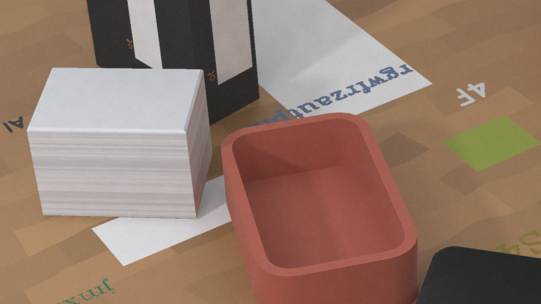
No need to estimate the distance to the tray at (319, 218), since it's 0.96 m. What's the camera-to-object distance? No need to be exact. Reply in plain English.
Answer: Using the given value, 0.96 m.
